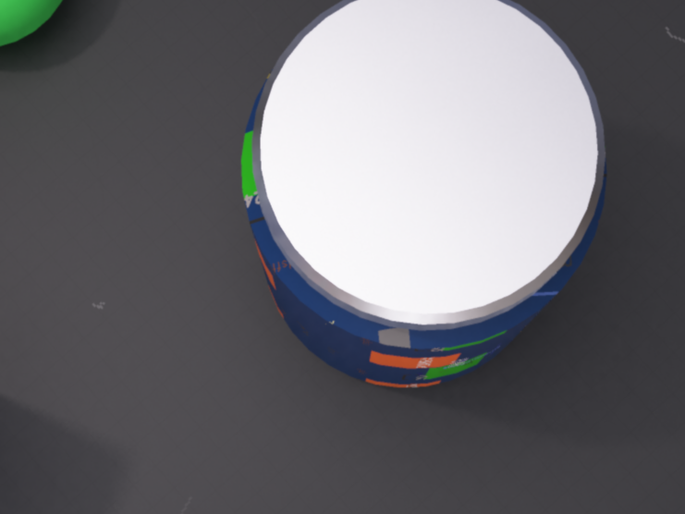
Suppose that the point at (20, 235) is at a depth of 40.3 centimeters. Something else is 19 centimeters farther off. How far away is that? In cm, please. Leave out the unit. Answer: 59.3
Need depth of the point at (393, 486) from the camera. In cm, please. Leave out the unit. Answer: 39.3
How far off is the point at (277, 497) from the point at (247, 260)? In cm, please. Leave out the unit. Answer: 6
